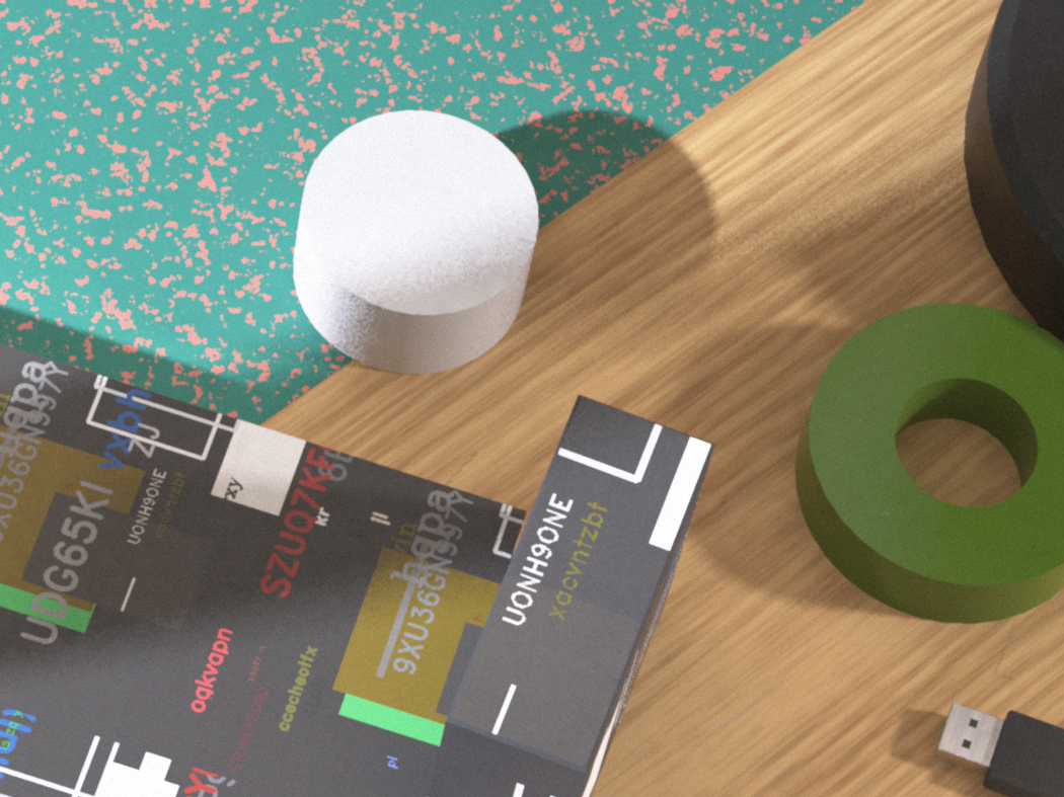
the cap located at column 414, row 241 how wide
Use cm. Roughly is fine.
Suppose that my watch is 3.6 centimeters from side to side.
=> about 5 centimeters
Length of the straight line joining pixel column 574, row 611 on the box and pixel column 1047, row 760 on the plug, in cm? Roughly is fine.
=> about 13 centimeters
